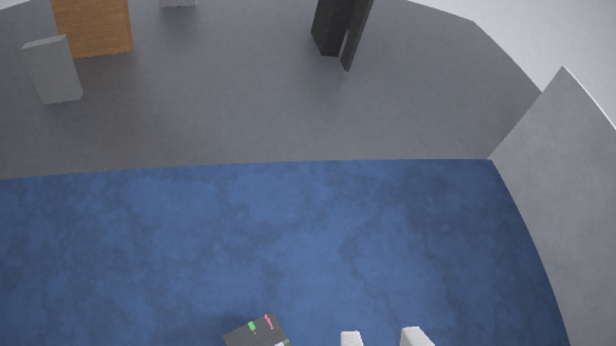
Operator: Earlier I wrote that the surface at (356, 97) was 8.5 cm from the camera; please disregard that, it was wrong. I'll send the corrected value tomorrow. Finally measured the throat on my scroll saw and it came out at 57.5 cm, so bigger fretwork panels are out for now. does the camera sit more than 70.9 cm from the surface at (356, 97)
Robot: Yes.
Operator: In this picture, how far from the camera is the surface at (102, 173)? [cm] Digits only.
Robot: 46.5
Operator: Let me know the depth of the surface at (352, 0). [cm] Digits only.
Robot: 211.3
